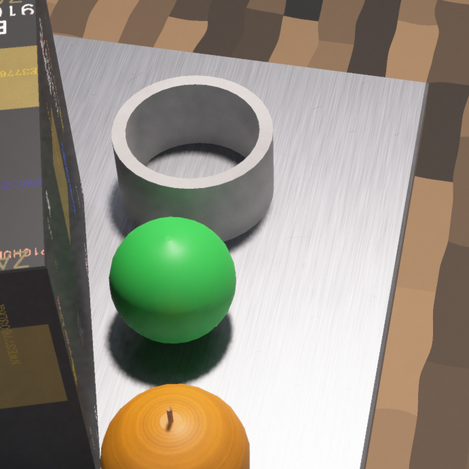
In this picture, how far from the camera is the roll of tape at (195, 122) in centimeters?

~75.3 cm

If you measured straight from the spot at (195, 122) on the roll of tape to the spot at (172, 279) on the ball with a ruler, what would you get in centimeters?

~16.2 cm

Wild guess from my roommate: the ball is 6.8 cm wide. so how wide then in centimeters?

~6.5 cm

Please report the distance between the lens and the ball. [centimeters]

~62.4 cm

